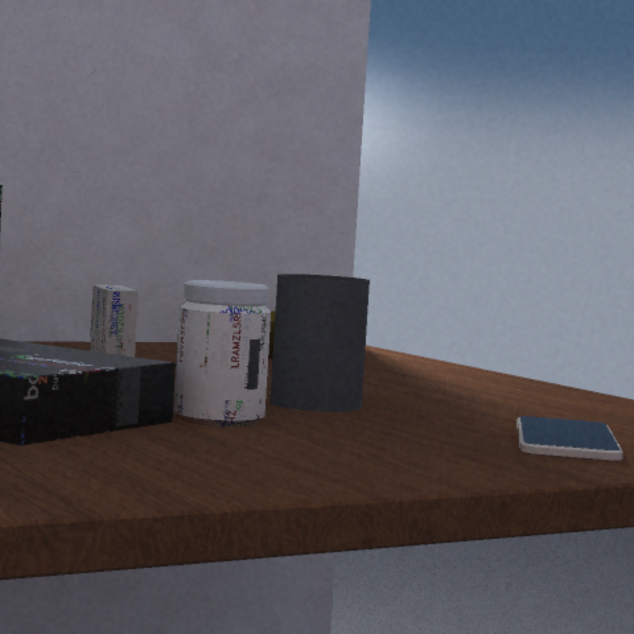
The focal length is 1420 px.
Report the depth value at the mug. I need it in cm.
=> 117.4
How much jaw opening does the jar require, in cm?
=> 6.9
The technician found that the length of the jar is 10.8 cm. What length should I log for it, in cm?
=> 10.8
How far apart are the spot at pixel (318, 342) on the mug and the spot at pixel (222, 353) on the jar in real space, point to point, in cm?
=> 14
